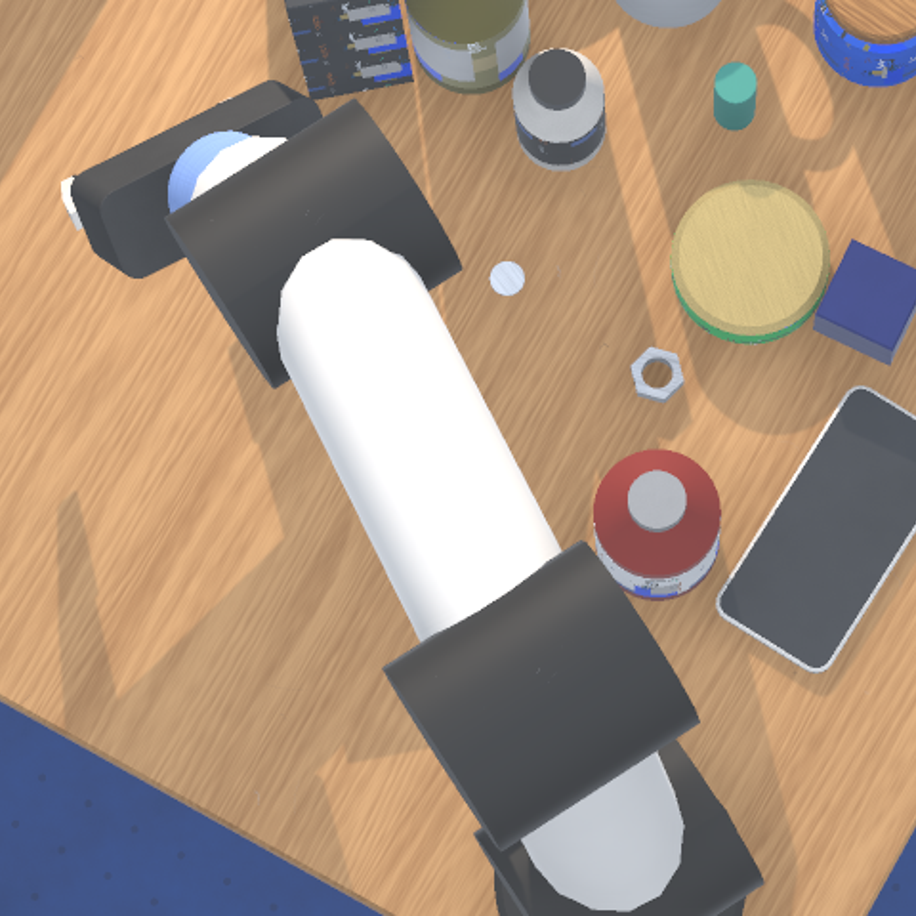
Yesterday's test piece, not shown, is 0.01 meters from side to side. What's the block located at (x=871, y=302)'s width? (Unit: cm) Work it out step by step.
Depth ~ 302.5 cm
Edge pixels: (830, 283), (911, 321)
Apparent span = sqrt((911 - 830)**2 + (321 - 283)**2) = 89 px
Focal length ~ 5690 px
Actual span = depth * apparent span / focal length = 302.5 * 89 / 5690 = 4.7 cm
